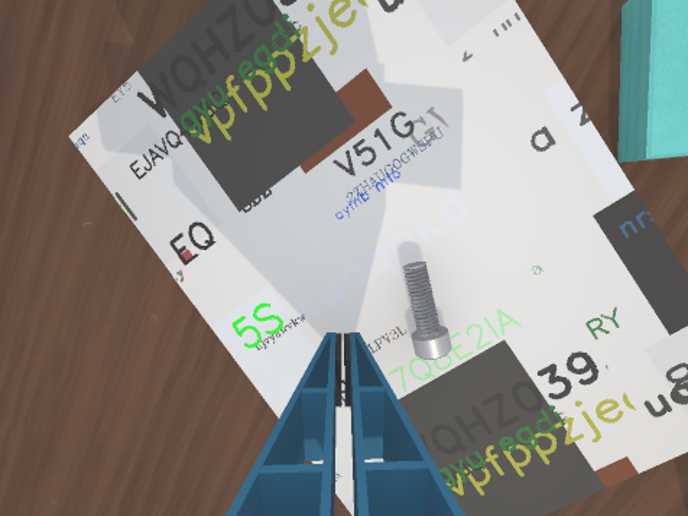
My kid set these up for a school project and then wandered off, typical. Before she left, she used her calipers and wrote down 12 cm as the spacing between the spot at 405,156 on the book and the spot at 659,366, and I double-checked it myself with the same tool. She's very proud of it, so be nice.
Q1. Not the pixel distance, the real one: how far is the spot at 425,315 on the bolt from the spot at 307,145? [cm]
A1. Around 7.6cm.

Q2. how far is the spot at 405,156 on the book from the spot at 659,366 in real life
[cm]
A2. 12cm.

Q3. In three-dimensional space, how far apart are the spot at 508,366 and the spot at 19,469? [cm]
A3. Around 26.4cm.

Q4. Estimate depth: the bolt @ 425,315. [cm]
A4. Around 13.1cm.

